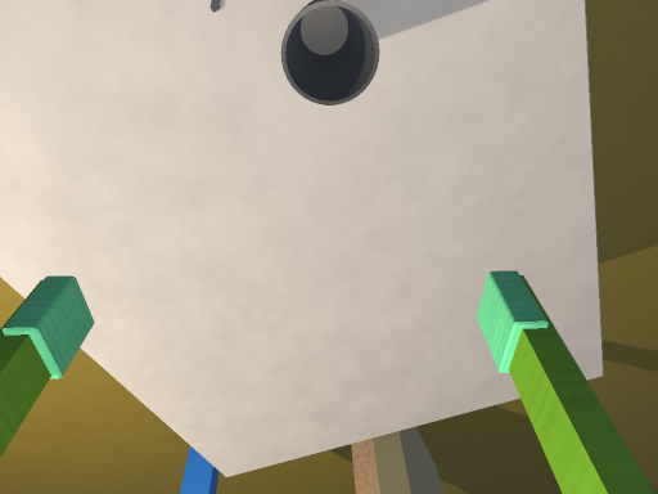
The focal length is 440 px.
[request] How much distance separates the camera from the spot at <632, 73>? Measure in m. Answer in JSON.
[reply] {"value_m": 1.132}
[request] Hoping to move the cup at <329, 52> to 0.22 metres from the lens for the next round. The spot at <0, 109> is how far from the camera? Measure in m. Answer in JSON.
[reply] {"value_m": 0.402}
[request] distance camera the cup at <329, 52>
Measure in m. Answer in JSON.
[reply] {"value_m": 0.384}
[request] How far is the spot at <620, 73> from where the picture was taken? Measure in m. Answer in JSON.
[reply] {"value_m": 1.13}
